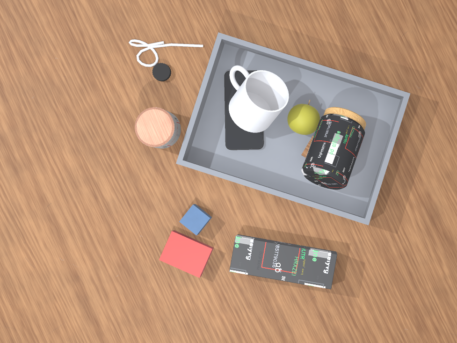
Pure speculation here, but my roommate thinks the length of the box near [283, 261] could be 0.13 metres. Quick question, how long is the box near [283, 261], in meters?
0.19

